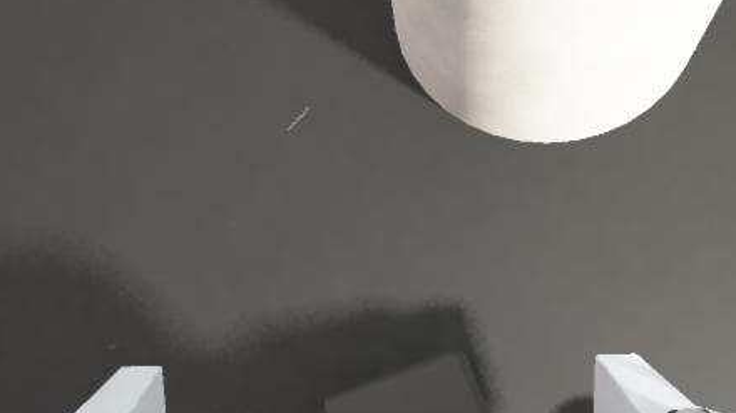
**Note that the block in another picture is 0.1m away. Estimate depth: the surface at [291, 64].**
0.239m

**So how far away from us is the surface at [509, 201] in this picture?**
0.22m

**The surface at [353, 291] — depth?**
0.216m

